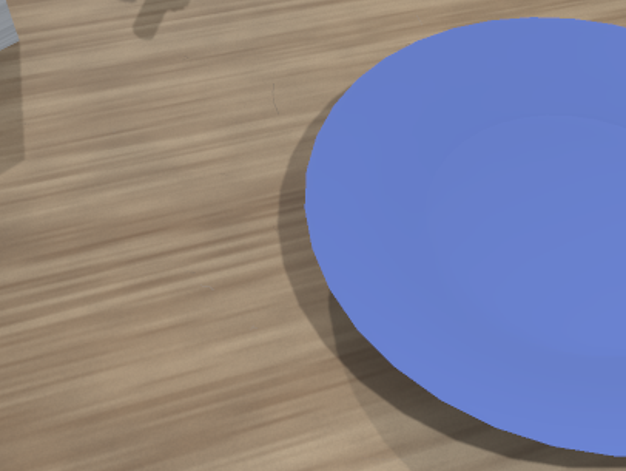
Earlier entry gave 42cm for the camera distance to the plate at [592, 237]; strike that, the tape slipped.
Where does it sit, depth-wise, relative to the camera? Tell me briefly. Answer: Roughly 32cm.
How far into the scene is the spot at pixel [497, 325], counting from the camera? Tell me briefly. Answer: Somewhere near 29.6cm.
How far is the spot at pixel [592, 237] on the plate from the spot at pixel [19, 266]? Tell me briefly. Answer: Looks like 20.3cm.
